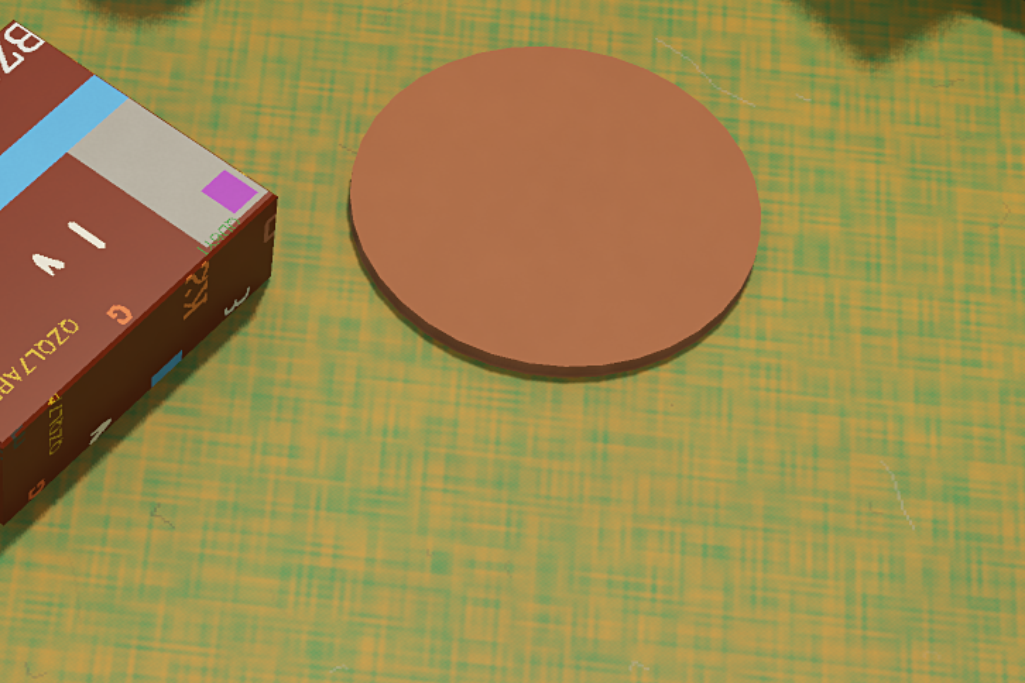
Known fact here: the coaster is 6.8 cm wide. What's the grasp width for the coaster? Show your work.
True size ≈ 6.8 cm (from the question)
So the width is 6.8 cm.
